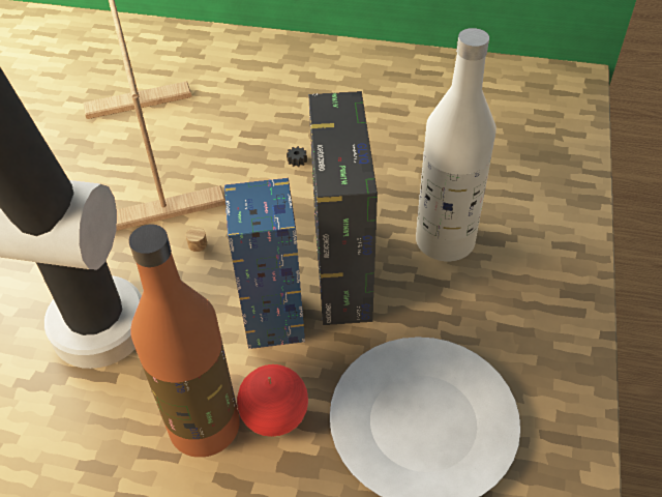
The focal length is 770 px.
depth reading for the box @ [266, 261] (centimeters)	77.5
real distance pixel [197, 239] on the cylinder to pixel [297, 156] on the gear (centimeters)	19.8
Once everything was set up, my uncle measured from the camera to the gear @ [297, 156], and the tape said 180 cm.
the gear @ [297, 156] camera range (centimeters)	180
